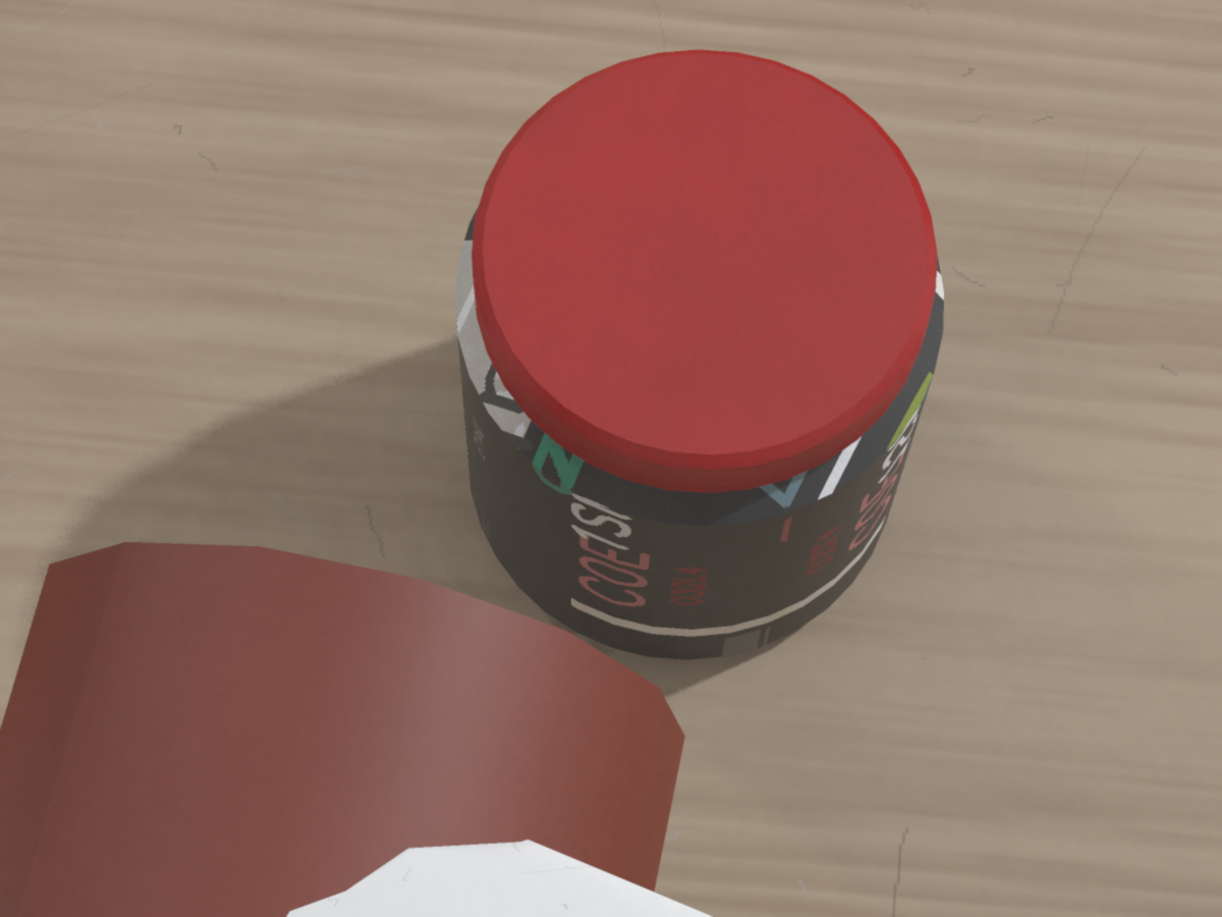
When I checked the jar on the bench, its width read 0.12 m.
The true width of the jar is 0.12 m.
